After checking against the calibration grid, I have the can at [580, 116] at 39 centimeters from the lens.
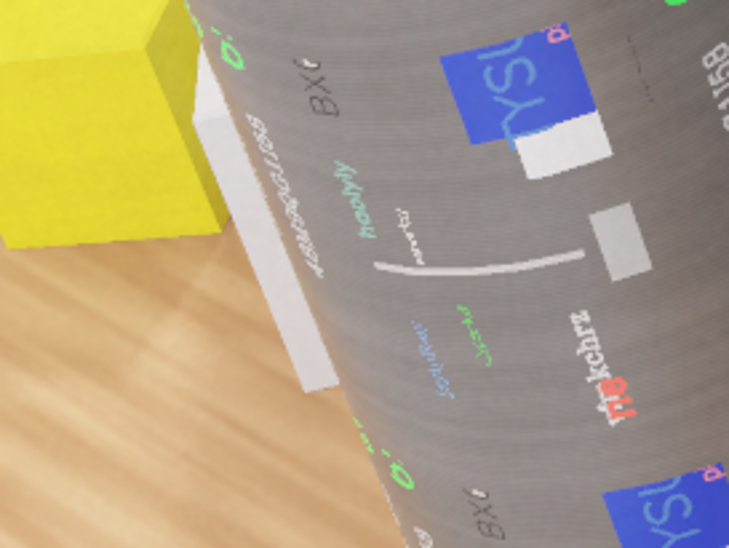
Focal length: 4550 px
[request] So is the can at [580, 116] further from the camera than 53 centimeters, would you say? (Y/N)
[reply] N
